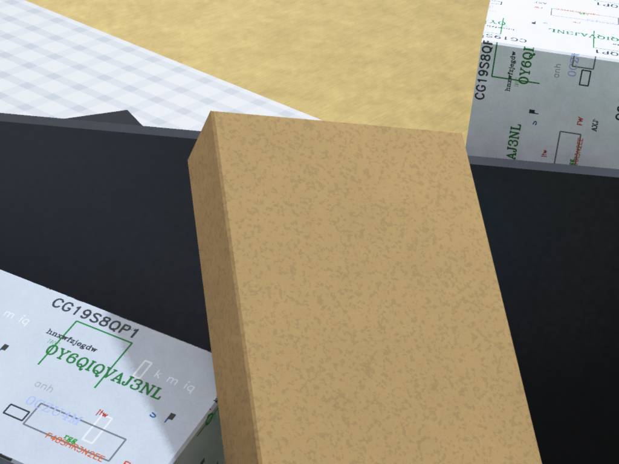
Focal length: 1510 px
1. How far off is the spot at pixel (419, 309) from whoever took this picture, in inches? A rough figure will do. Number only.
17
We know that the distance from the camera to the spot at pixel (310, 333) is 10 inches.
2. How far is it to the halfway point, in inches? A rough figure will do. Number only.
5
